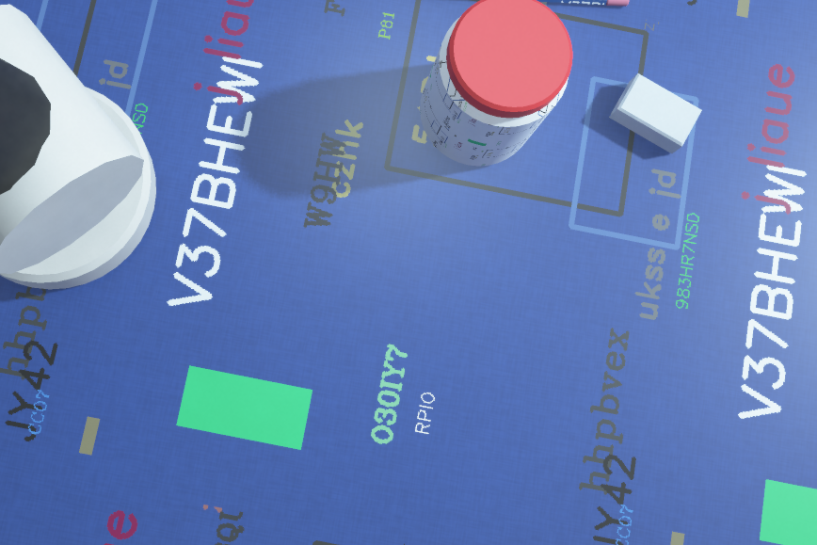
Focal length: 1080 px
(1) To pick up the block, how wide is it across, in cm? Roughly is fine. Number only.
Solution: 3
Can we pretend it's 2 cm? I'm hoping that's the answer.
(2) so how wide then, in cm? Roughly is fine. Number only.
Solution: 3
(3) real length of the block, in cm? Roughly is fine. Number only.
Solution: 5
